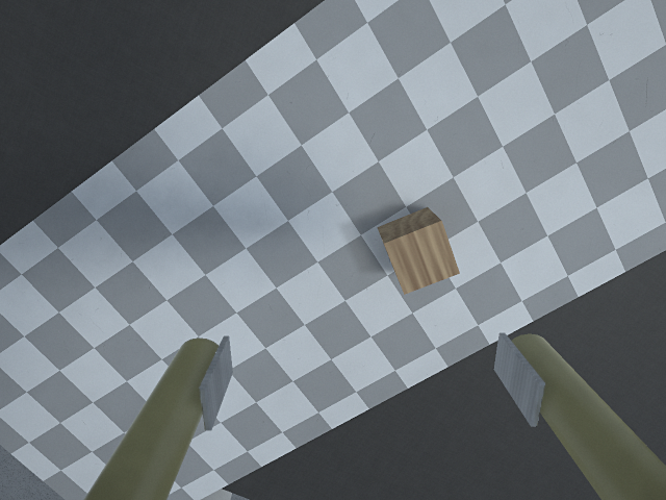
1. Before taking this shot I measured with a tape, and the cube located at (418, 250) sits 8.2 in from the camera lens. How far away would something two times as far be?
16.4 in
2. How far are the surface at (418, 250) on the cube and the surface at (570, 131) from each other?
about 4.3 in
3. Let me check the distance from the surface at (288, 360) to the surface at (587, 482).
about 9.8 in
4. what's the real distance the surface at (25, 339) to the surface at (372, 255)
about 9.1 in
